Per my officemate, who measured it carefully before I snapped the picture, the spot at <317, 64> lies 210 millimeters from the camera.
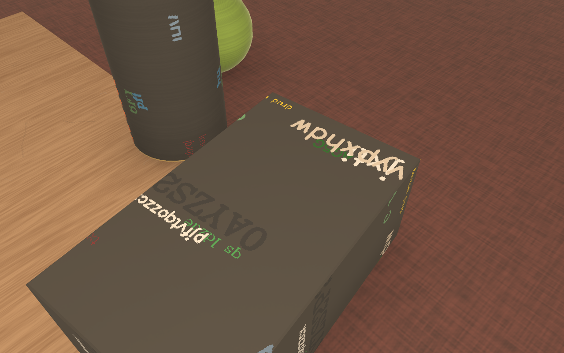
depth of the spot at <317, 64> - 210 millimeters.
